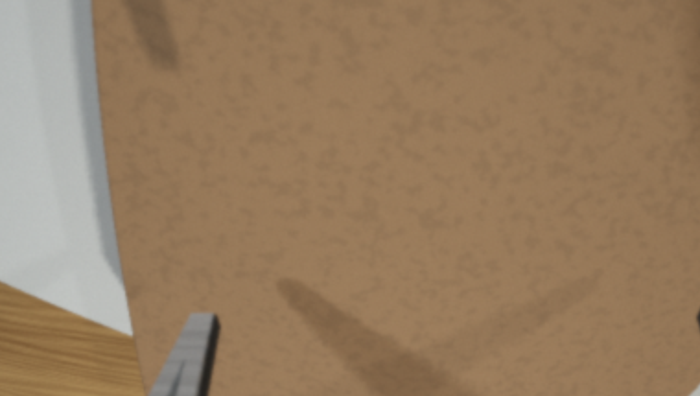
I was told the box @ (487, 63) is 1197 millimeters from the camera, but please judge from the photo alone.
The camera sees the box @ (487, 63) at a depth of 111 millimeters.
